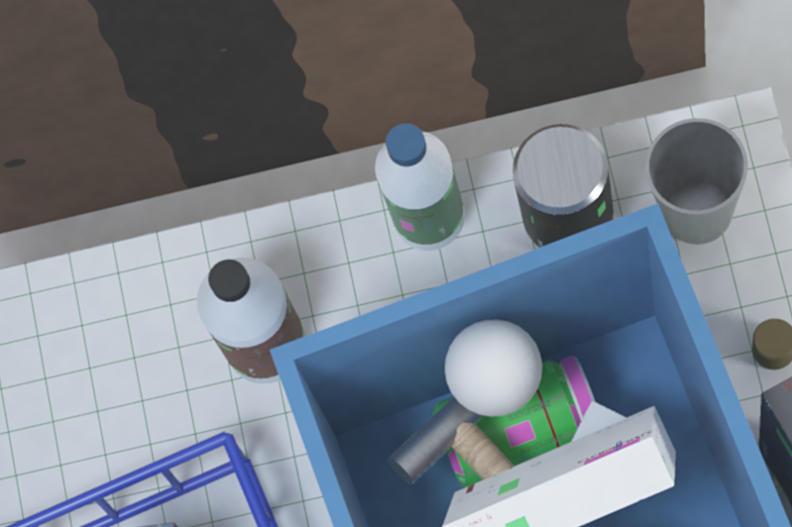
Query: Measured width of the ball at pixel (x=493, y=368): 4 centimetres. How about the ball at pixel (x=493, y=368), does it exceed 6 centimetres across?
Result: No
